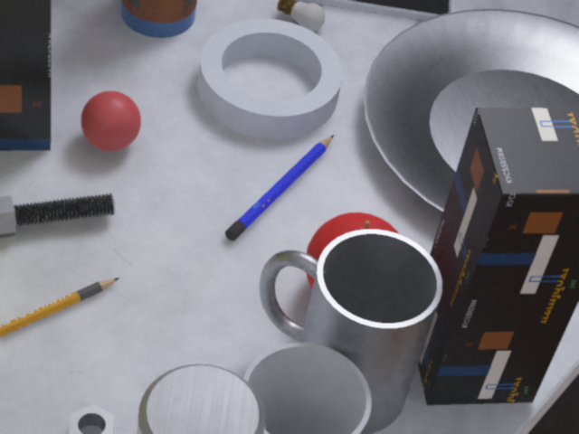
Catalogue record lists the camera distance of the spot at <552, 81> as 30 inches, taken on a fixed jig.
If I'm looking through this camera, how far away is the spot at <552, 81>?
30 inches
